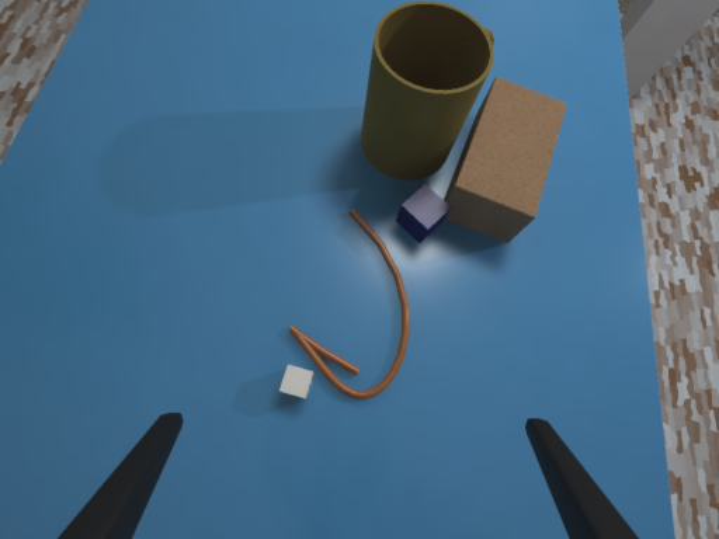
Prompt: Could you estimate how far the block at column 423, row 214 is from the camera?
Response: roughly 33 cm

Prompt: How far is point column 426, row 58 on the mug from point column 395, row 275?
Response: roughly 18.8 cm

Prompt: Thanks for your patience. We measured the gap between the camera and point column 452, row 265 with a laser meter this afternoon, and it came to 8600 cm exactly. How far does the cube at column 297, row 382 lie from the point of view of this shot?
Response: roughly 28.8 cm

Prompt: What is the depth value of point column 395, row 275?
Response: roughly 33.6 cm

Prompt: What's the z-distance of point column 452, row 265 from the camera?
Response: 8600 cm can't be right. It looks like about 34.9 cm.

